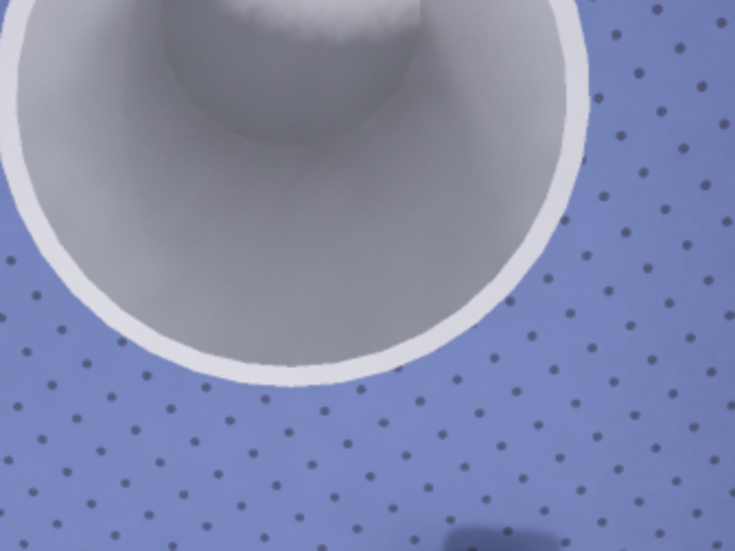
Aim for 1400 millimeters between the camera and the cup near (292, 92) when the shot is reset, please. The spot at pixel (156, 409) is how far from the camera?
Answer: around 304 millimeters
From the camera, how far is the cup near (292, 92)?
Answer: around 280 millimeters
